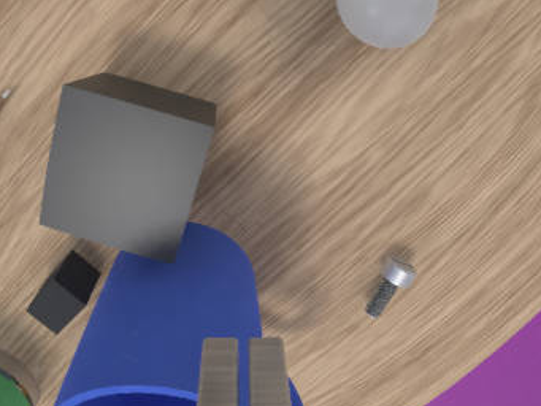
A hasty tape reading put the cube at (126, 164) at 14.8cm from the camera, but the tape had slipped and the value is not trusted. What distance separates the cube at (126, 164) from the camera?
14.1cm
